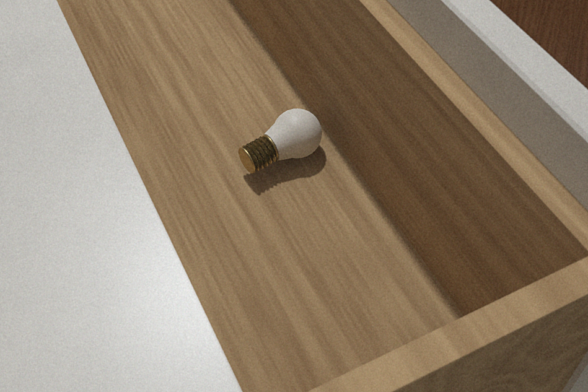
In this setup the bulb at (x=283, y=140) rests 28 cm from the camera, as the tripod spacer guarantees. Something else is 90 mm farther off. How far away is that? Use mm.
That would be 370 mm.
